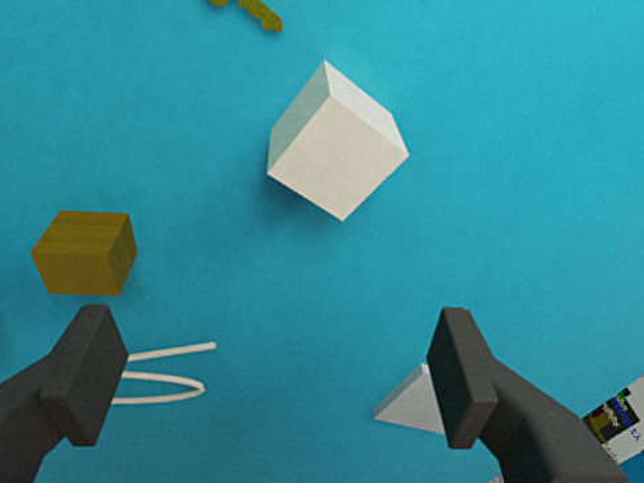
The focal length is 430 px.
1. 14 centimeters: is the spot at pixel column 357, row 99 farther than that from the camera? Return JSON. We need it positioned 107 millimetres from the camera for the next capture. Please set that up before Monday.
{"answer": true}
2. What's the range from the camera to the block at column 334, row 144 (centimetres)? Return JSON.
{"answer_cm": 19.5}
